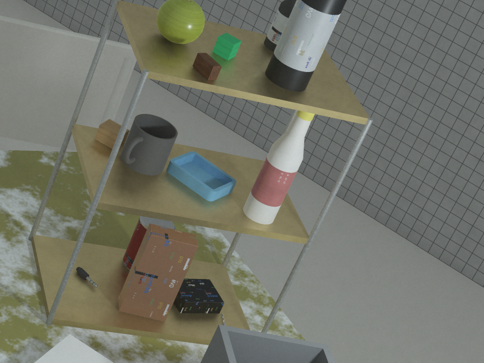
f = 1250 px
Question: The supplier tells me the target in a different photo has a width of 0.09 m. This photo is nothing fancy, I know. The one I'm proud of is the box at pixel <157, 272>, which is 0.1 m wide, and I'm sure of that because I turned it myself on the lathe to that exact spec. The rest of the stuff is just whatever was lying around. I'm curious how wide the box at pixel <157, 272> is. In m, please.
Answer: 0.1

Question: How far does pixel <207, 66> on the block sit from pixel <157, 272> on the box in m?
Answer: 0.45

